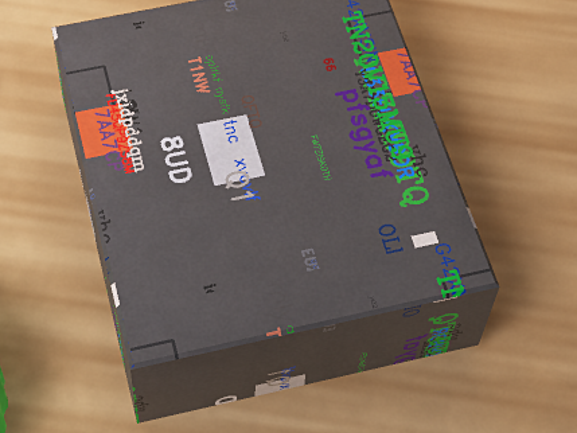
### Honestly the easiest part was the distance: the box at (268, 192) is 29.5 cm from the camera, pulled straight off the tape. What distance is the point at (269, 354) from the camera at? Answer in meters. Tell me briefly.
Depth: 0.286 m.

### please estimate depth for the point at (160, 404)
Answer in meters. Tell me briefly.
0.293 m from the camera.

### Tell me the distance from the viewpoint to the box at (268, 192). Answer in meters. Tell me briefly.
It's 0.295 m.

